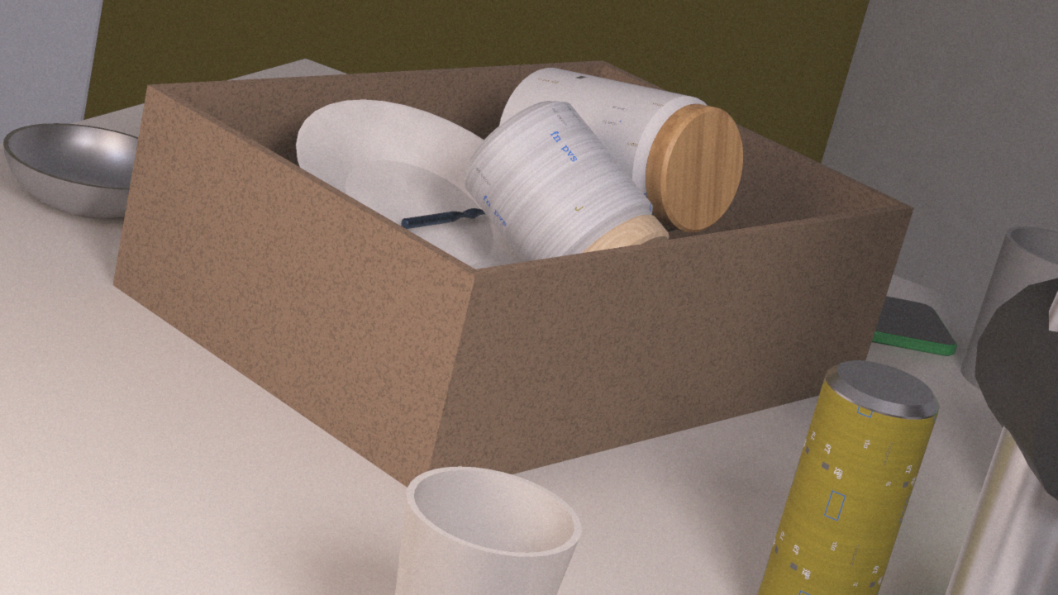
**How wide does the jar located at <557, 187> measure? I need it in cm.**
The width of the jar located at <557, 187> is 7.1 cm.

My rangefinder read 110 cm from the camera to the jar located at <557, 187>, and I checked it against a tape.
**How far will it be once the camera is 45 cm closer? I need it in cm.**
That comes to 65 cm.

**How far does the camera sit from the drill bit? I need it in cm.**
The camera sees the drill bit at a depth of 117.3 cm.

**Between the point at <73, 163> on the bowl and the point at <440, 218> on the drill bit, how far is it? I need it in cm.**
The 3D distance between the point at <440, 218> on the drill bit and the point at <73, 163> on the bowl comes to 28.2 cm.

